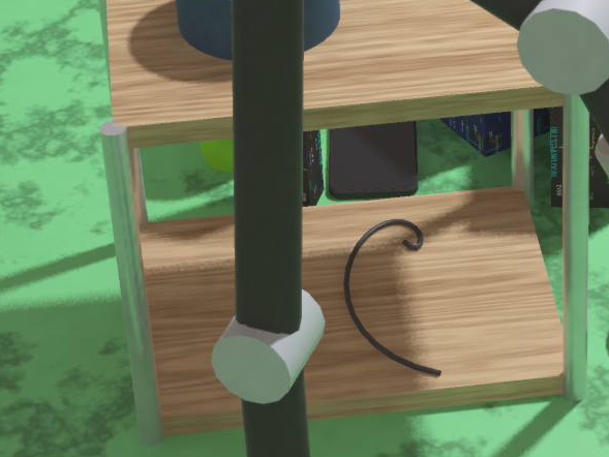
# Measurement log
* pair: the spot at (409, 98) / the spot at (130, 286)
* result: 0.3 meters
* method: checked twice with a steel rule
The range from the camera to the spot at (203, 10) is 2.21 meters.
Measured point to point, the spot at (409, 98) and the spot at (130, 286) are 0.3 meters apart.
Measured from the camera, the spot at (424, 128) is 2.74 meters away.
